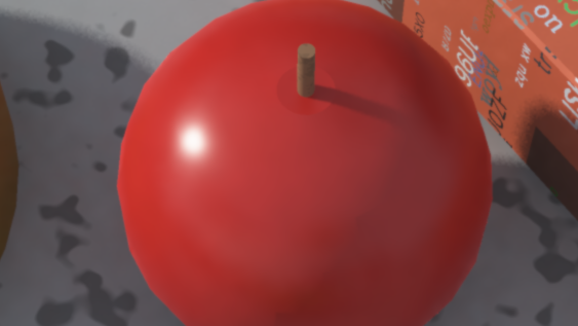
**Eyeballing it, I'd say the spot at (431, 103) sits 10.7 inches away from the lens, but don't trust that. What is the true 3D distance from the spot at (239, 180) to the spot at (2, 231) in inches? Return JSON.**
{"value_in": 2.6}

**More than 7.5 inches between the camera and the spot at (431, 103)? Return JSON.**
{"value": true}

